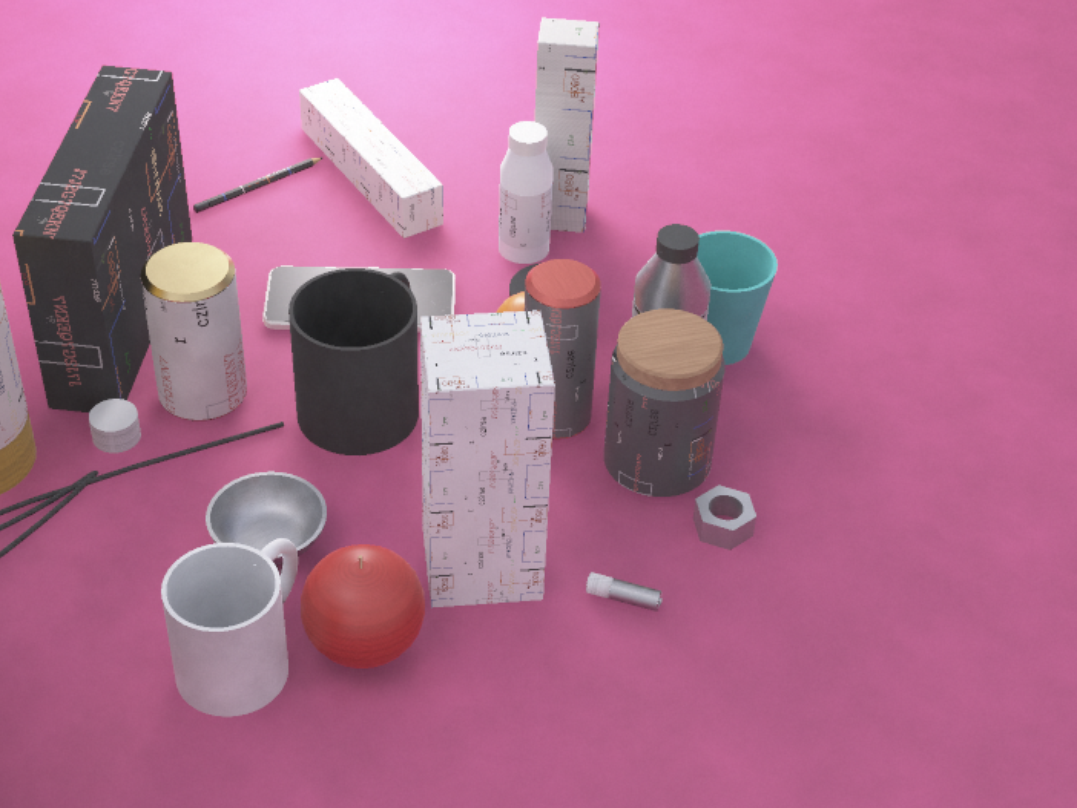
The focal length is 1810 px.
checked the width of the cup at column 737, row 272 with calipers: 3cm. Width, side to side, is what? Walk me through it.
Actual size = 3.0 cm (given)
So the width is 3.0 cm.
